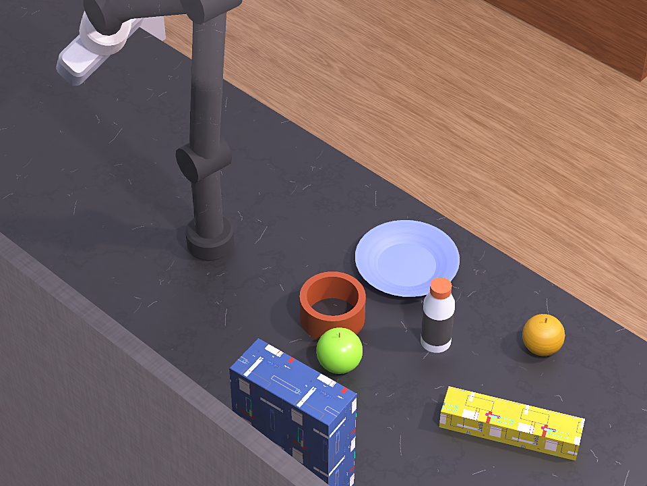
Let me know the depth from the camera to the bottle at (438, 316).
2 m

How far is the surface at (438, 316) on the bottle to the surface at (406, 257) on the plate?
0.2 m

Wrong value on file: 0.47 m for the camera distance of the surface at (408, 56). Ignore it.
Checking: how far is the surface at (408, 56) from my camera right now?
3.52 m

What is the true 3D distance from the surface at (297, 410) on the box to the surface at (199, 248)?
0.5 m

